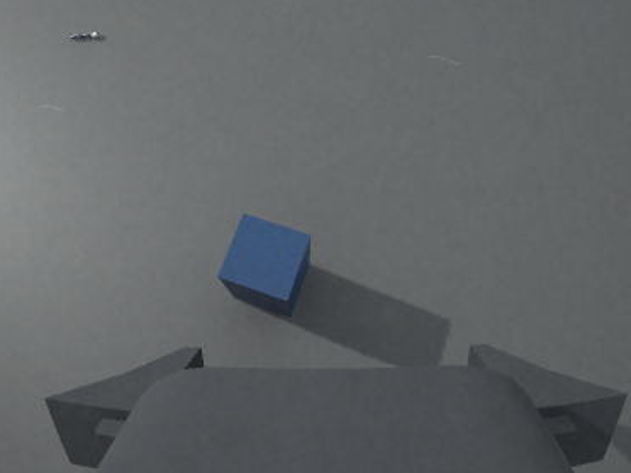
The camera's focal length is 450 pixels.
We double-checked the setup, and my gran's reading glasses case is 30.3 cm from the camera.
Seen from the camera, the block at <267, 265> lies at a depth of 16.1 cm.
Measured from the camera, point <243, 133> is 22.5 cm away.
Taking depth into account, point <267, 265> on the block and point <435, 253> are 8.7 cm apart.
